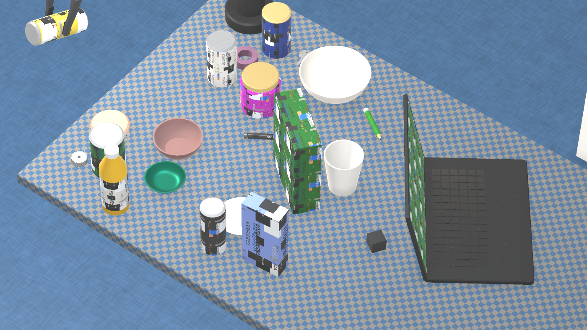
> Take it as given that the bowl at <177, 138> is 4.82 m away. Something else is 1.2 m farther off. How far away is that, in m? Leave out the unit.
6.02
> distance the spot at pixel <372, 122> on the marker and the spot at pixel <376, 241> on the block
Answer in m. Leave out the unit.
0.35
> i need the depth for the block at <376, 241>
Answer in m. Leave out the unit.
4.61
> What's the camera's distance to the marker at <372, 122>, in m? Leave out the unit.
4.85
